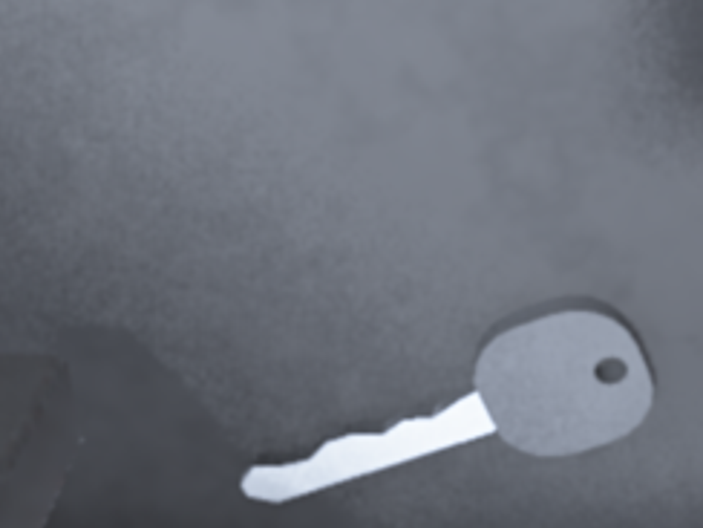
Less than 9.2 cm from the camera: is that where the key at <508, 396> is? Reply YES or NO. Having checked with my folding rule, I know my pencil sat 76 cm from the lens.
NO

